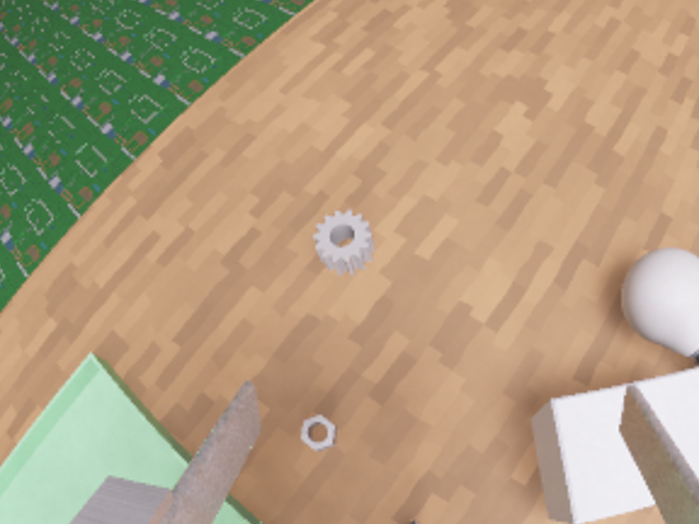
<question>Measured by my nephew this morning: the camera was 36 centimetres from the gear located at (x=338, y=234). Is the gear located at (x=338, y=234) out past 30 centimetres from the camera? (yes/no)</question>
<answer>yes</answer>
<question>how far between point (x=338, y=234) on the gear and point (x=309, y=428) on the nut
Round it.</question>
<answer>13 centimetres</answer>
